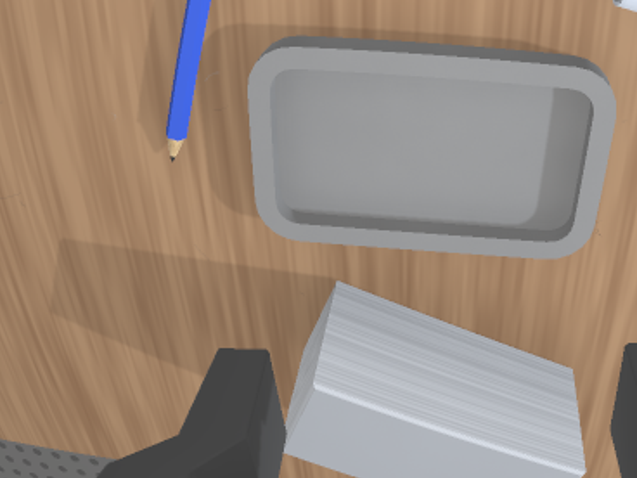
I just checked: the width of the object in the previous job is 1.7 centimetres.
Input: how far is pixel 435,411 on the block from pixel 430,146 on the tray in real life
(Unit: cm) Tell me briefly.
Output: About 9 centimetres apart.
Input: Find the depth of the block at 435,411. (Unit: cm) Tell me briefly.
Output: Around 24 centimetres.
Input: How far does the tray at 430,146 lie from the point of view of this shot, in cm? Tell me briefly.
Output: Maybe 24 centimetres.
